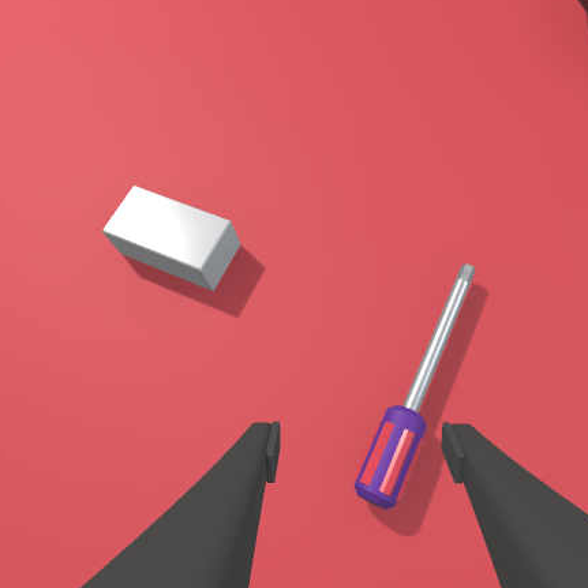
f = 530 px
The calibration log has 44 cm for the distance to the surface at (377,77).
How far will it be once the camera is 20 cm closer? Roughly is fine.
24 cm.
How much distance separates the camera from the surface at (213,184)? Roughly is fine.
41 cm.
